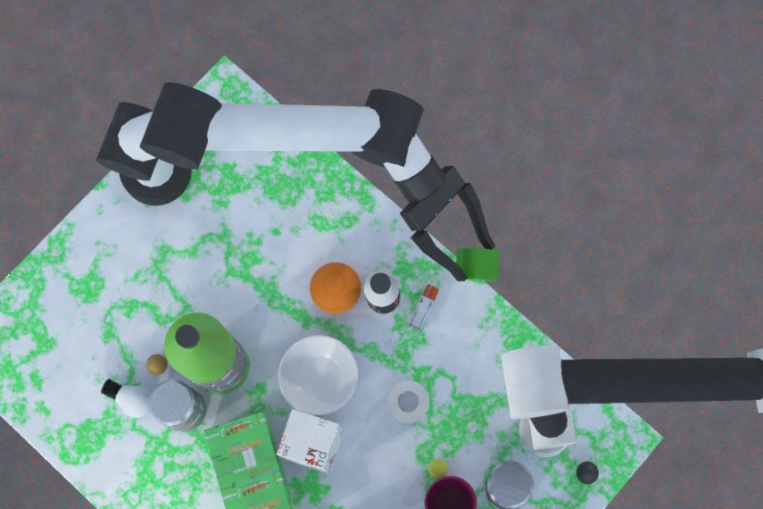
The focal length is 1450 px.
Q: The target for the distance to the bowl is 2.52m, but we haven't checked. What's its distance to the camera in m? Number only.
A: 2.21
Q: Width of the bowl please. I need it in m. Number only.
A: 0.12
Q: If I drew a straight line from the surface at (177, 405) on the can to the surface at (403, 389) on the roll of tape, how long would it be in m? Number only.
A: 0.34
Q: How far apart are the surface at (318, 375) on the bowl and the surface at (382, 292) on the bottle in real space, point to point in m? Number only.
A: 0.2
